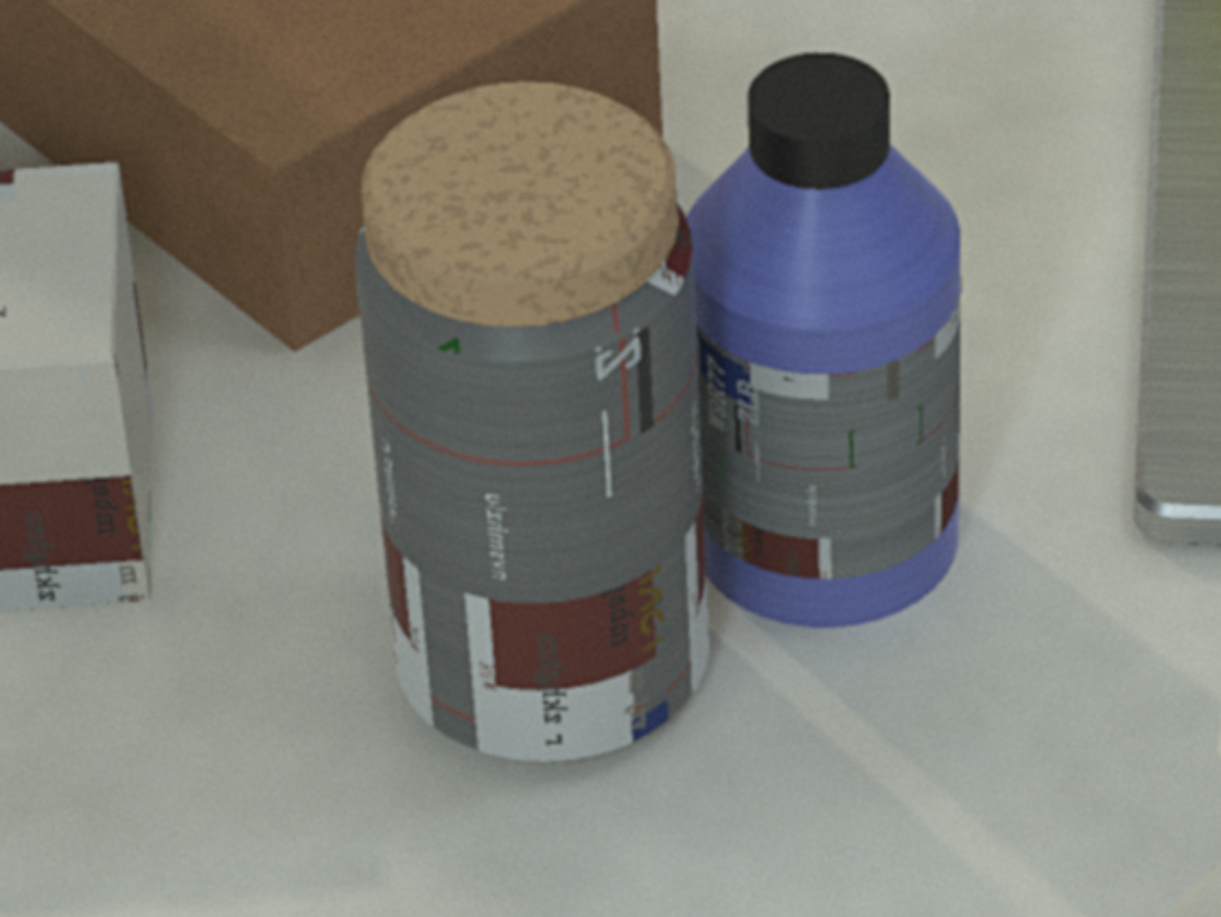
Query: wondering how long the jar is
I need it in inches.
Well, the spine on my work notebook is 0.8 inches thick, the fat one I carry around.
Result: ~5.8 inches
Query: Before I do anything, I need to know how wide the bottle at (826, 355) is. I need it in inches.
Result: ~2.2 inches
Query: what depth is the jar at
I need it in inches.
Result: ~39.7 inches
